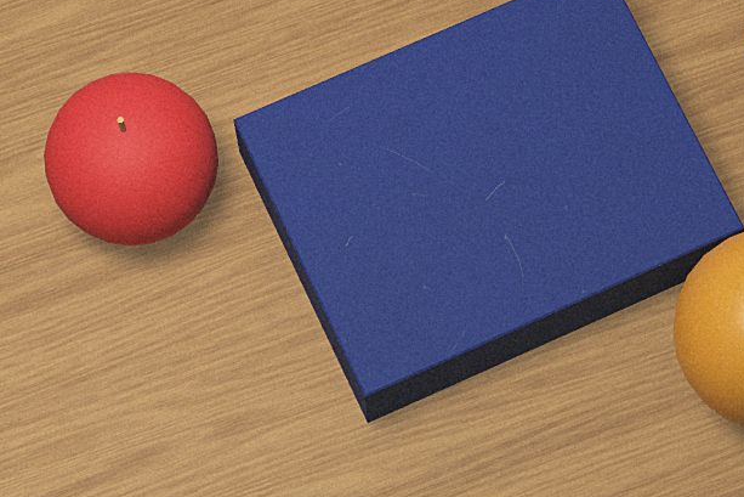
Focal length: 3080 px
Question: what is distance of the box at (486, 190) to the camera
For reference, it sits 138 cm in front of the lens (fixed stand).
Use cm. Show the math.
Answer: Depth = 138.0 cm (as stated)
So the depth is 138.0 cm.
